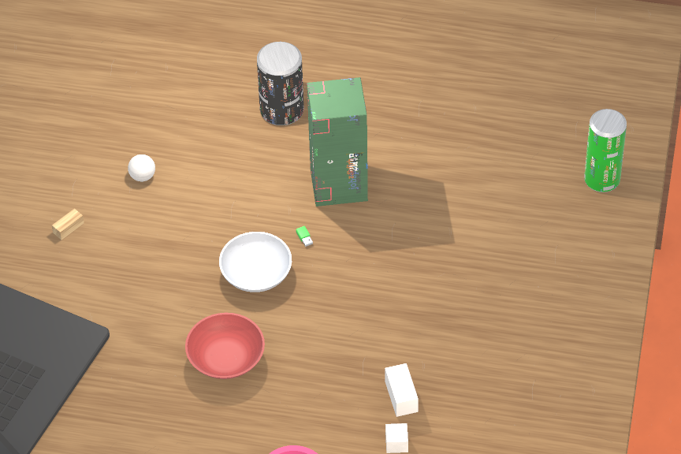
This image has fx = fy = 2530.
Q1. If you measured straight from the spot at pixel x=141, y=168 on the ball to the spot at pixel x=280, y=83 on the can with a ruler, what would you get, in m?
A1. 0.24

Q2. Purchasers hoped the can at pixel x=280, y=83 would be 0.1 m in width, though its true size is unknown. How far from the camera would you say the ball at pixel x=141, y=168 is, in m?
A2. 3.69

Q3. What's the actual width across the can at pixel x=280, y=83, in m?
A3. 0.06

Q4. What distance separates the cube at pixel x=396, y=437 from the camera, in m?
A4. 3.41

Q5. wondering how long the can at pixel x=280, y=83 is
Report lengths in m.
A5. 0.13

